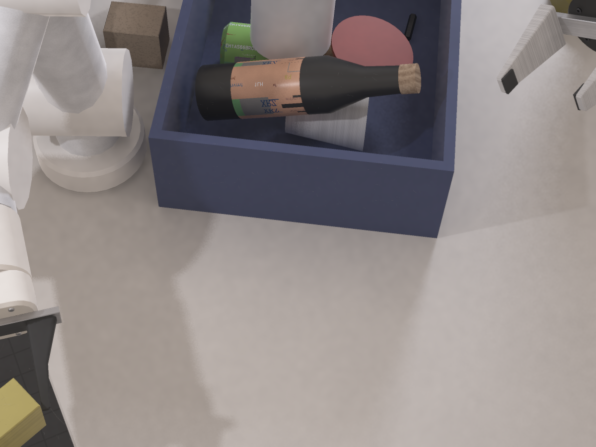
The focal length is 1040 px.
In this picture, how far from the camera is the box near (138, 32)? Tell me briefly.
The camera sees the box near (138, 32) at a depth of 1.18m.
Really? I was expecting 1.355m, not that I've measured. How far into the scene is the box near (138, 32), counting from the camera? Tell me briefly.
The box near (138, 32) is at a depth of 1.18m.
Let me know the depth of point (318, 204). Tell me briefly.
Point (318, 204) has a depth from the camera of 1.078m.
